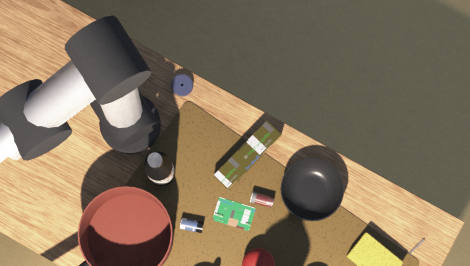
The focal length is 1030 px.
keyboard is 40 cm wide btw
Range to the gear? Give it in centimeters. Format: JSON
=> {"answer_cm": 233}
